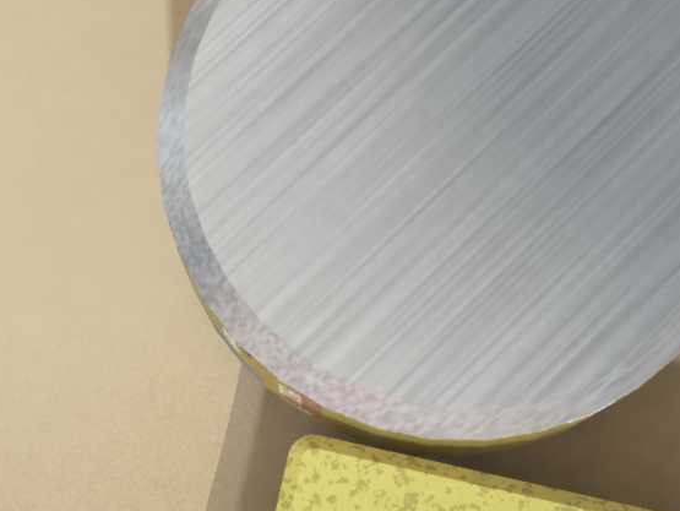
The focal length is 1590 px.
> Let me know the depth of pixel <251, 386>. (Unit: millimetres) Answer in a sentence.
It's 247 mm away.
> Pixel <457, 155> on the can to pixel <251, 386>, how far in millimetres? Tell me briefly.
Close to 53 mm.
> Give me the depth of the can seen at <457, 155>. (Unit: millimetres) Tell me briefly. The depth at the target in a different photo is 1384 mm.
Depth: 219 mm.
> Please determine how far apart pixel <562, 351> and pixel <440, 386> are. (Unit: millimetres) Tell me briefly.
About 17 mm apart.
